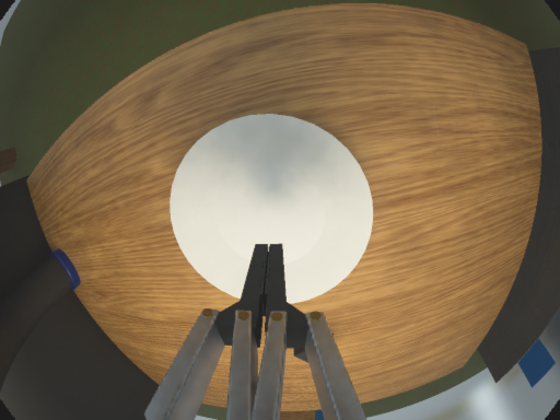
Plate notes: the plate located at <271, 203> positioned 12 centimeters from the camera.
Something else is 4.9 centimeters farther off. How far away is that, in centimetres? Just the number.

16.9

